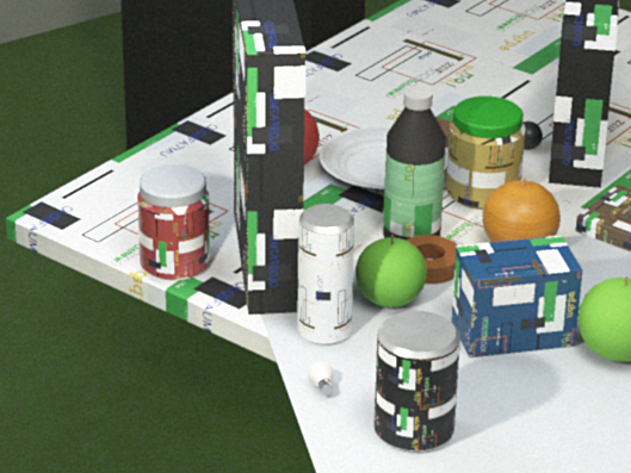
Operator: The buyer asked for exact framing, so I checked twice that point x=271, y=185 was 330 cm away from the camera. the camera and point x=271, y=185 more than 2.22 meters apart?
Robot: Yes
